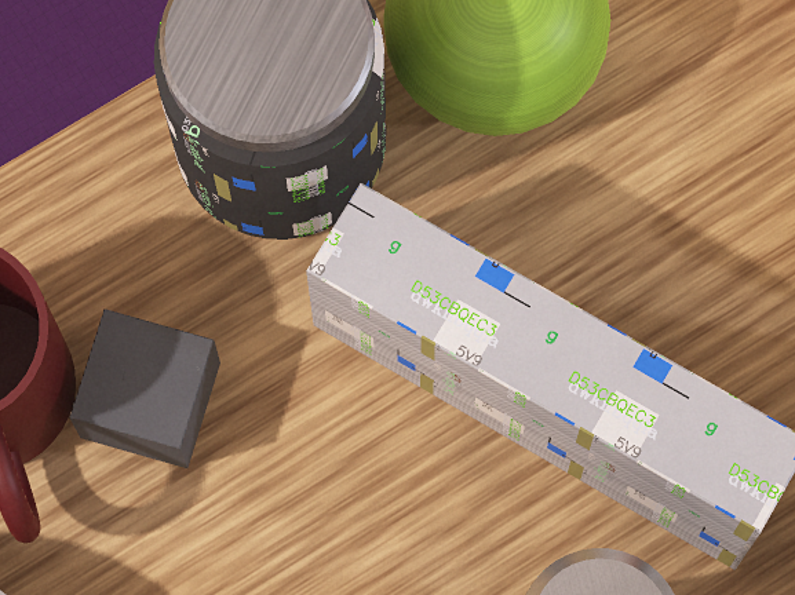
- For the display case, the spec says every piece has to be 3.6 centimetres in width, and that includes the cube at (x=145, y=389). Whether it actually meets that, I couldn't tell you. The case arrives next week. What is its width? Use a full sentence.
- Width-wise, the cube at (x=145, y=389) comes in at 4.6 centimetres.
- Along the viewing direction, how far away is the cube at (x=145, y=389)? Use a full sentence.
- The camera is separated from the cube at (x=145, y=389) by 114.3 centimetres.
